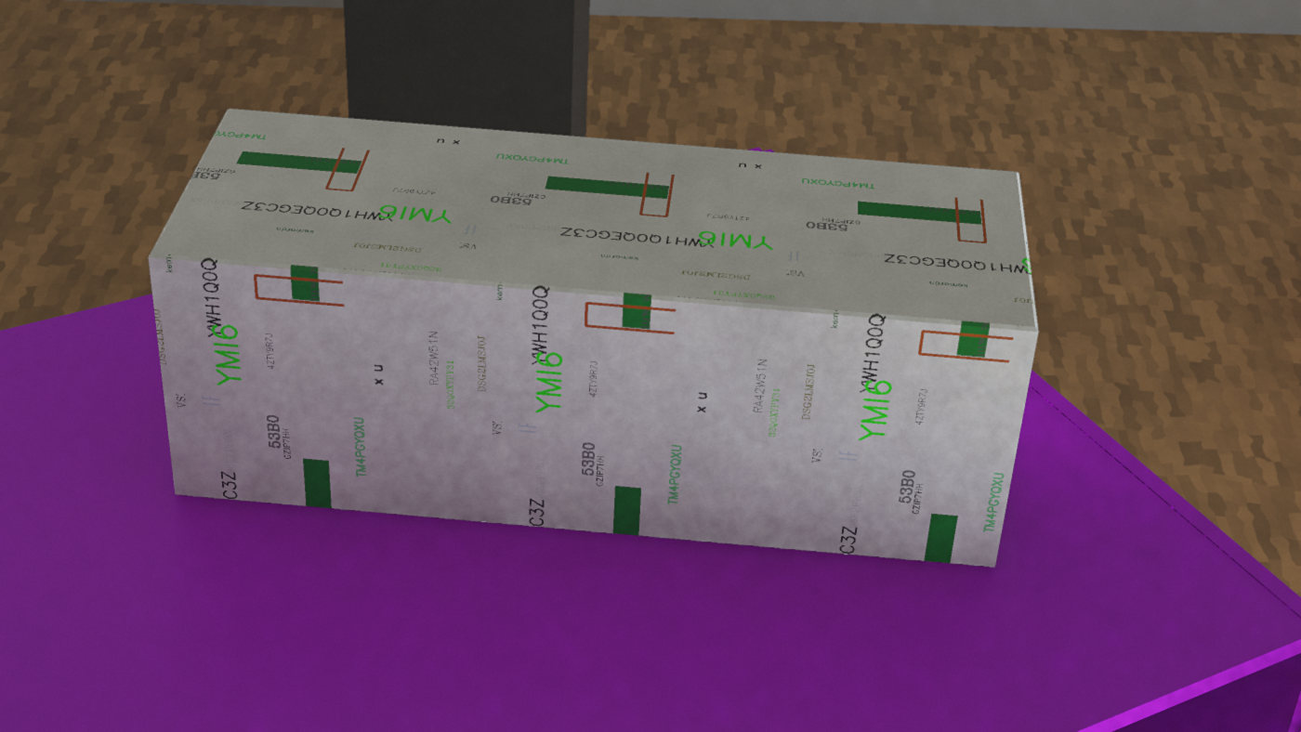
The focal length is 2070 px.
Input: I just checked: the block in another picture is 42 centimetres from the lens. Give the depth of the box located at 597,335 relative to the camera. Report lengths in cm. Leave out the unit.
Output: 48.9
